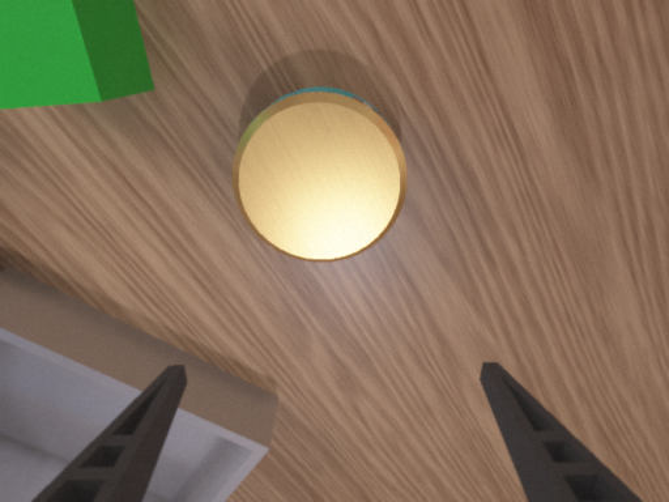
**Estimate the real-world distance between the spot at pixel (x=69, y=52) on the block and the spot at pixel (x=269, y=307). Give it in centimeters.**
17

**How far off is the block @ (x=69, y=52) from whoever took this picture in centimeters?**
16

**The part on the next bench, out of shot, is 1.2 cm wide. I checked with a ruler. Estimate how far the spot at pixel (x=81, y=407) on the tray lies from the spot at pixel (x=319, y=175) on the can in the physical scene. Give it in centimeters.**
26

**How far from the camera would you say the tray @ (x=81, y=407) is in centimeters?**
31

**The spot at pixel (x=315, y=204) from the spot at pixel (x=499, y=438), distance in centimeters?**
24

